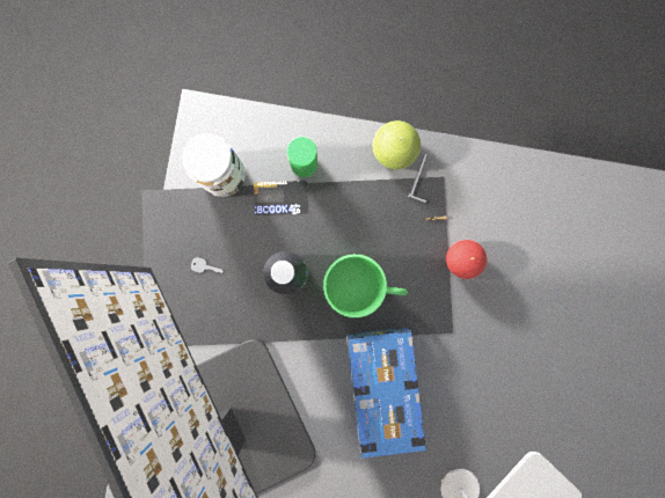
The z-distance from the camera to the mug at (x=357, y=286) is 85.3 cm.
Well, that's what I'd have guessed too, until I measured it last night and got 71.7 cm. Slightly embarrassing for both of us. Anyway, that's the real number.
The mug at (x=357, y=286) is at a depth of 71.7 cm.
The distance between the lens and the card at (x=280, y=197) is 72.5 cm.
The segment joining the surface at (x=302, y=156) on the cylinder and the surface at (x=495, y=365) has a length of 37.7 cm.
